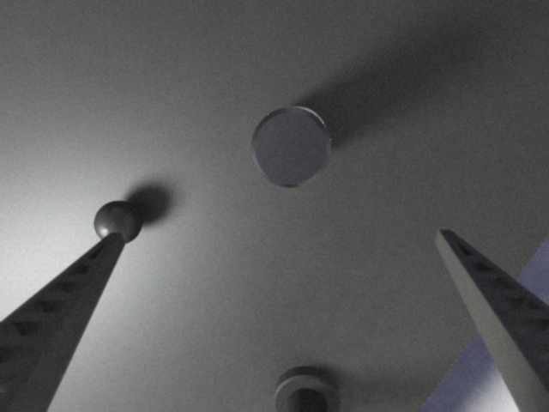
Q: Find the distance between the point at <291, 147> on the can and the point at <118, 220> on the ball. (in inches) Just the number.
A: 9
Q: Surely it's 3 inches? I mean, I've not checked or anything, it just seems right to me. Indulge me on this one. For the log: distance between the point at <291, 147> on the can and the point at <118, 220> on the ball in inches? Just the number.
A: 9
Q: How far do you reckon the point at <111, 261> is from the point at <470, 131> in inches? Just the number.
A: 16
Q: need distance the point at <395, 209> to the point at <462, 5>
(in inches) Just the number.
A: 9
